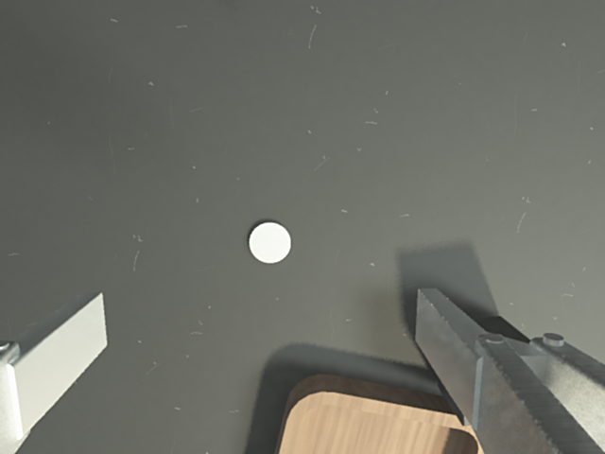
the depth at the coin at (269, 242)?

25.2 centimeters

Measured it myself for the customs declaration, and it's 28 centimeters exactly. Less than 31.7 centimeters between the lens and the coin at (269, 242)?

yep

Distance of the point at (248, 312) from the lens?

29 centimeters

